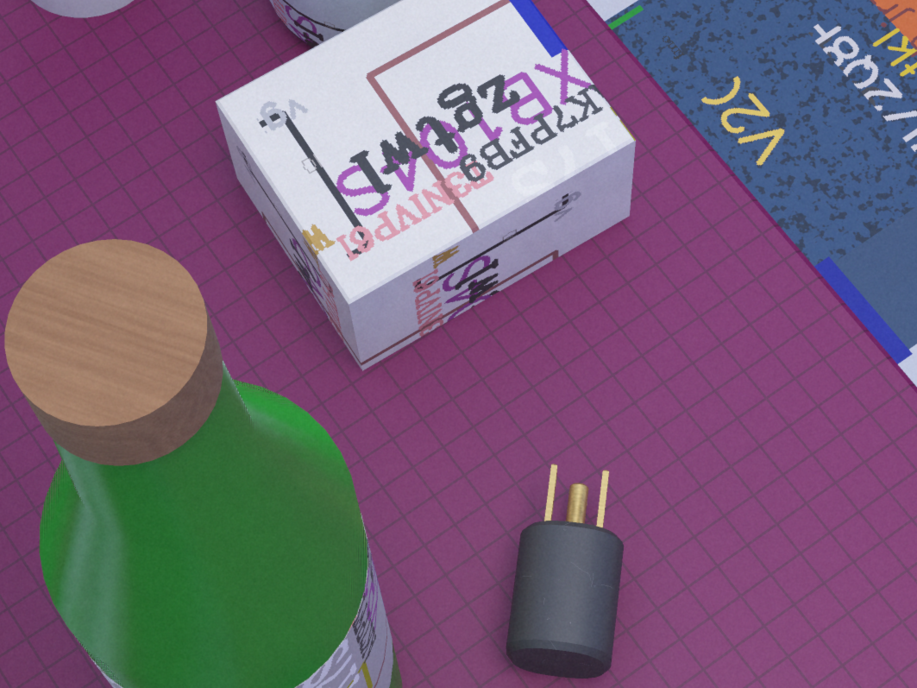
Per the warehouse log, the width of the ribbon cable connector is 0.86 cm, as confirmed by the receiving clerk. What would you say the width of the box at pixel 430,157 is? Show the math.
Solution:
Depth: about 55.4 cm
Edges: (279, 241), (580, 66)
Size in pixels = sqrt((580 - 279)^2 + (241 - 66)^2) = 348 px
Focal length: about 2140 px
Physical size = depth * size in pixels / focal length = 55.4 * 348 / 2140 = 9.0 cm
